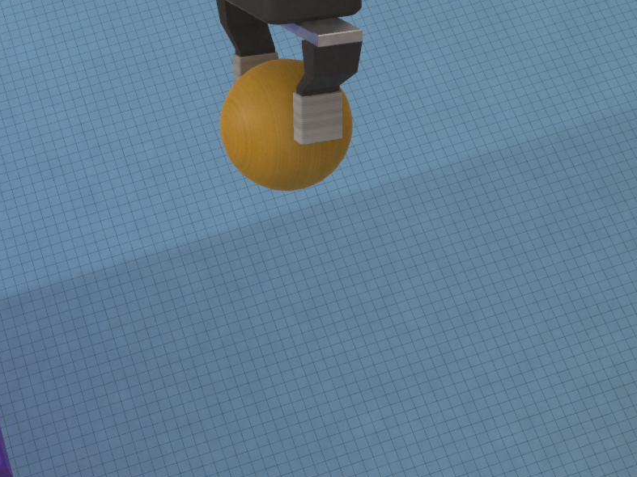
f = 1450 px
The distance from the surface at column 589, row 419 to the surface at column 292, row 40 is 61 cm.
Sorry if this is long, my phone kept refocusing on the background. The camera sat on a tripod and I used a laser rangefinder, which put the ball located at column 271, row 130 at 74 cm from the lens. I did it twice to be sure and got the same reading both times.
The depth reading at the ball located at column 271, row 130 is 74 cm.
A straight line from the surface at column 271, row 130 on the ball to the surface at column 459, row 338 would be 97 cm long.
